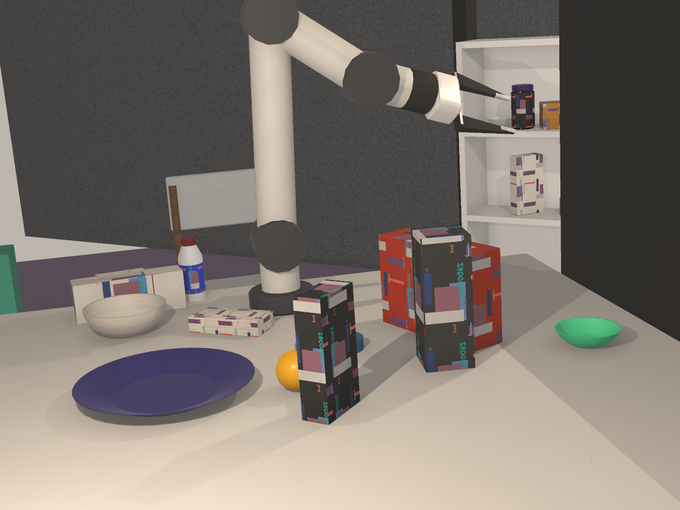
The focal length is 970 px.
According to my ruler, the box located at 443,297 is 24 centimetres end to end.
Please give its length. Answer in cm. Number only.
24
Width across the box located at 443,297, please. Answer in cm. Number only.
10
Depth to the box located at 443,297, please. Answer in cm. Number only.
158
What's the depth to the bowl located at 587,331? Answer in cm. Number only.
172
